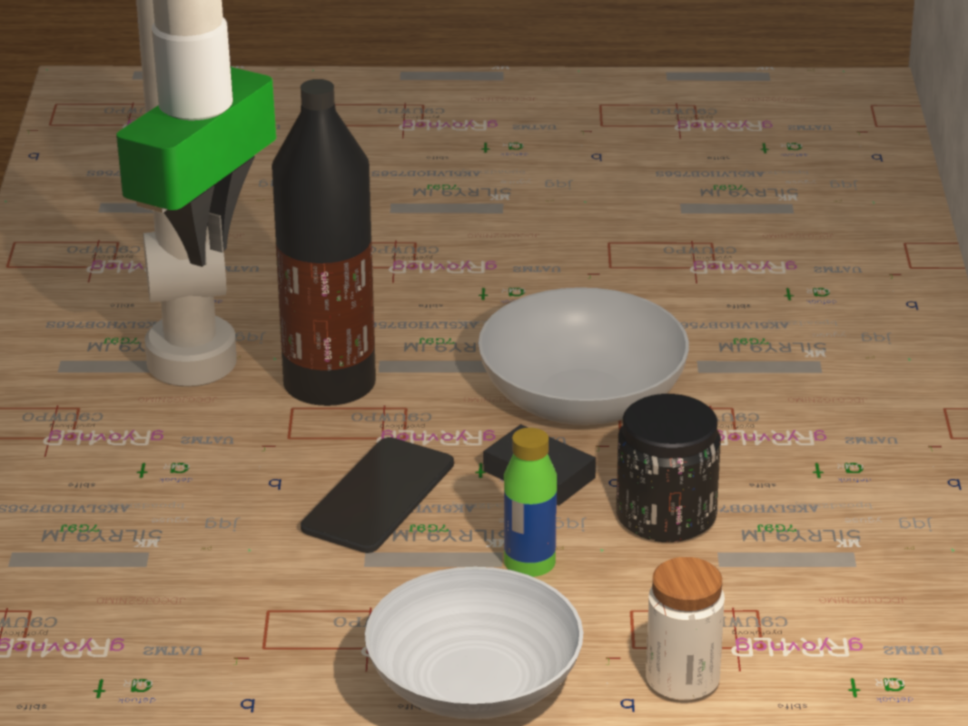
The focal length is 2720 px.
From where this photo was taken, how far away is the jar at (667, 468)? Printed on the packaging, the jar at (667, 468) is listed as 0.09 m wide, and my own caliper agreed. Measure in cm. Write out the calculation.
True size = 9.0 cm, as given
Edge pixels: (618, 466), (718, 469)
Size in pixels = sqrt((718 - 618)^2 + (469 - 466)^2) = 100 px
Depth = focal length * true size / size in pixels = 2720 * 9.0 / 100 = 244.8 cm
